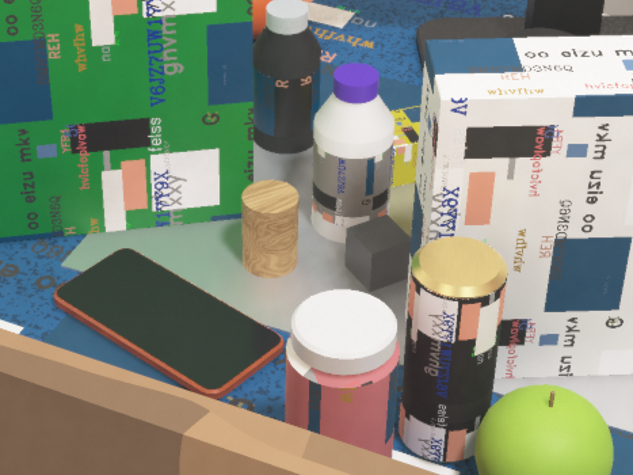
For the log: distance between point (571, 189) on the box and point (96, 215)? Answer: 35 cm
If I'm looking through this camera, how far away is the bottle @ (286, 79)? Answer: 116.2 cm
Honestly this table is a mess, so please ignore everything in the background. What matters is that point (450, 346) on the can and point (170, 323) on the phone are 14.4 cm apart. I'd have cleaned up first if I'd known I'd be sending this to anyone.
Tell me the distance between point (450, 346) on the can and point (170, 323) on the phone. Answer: 14.4 cm
